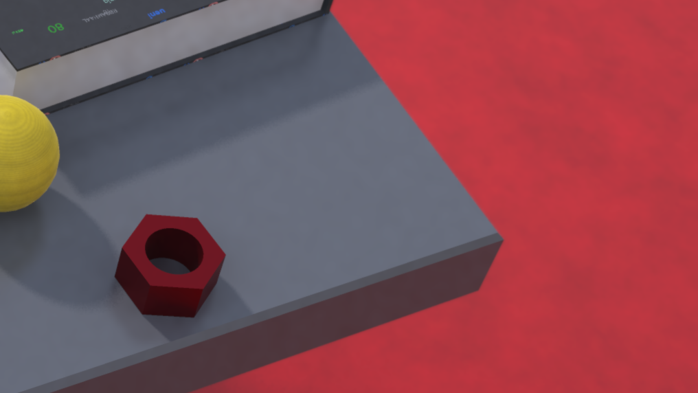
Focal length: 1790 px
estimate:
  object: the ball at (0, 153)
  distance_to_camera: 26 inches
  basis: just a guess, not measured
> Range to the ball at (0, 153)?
About 19.2 inches
